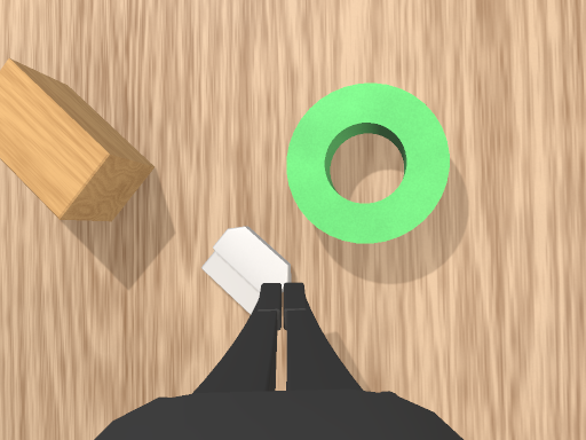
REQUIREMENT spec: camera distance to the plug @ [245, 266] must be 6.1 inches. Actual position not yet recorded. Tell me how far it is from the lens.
roughly 7.4 inches

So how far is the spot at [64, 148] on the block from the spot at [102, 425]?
roughly 5.3 inches

